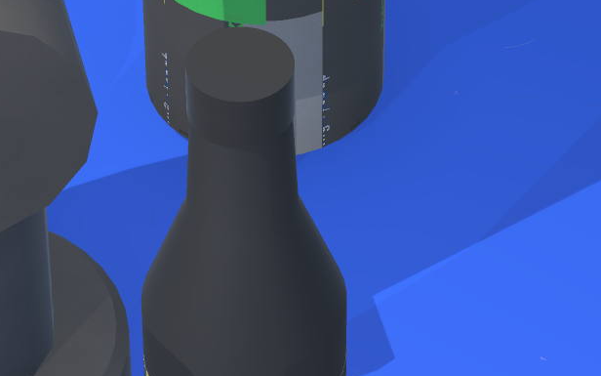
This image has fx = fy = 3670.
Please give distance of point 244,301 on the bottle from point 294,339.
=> 2 centimeters
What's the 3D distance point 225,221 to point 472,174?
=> 28.6 centimeters
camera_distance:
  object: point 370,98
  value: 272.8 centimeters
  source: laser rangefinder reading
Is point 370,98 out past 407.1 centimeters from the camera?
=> no
